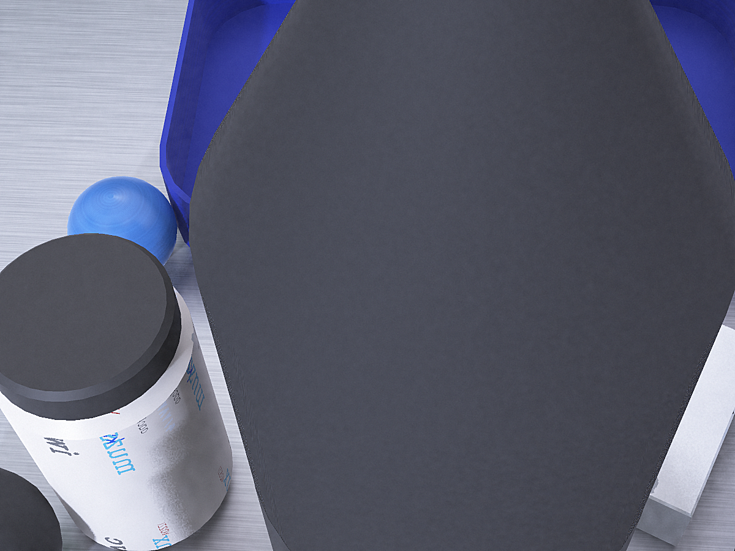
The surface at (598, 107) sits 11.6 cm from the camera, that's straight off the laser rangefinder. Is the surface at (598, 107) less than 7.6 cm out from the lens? No.
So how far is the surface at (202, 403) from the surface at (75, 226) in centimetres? 10.1
